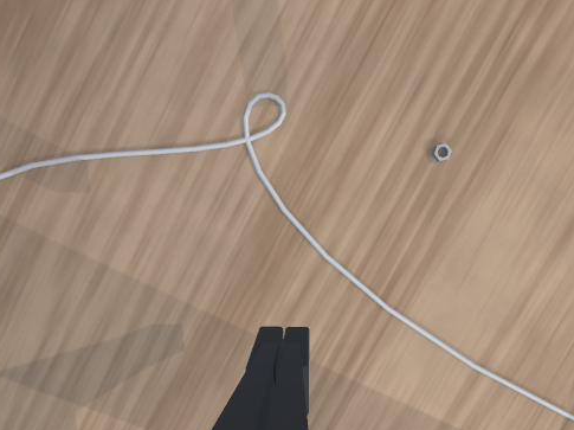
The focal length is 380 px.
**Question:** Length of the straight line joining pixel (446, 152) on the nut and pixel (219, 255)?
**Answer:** ~155 millimeters

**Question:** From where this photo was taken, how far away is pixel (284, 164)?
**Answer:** ~236 millimeters

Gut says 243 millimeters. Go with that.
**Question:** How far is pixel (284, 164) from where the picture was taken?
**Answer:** ~236 millimeters

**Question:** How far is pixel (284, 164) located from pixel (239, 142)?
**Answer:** ~30 millimeters

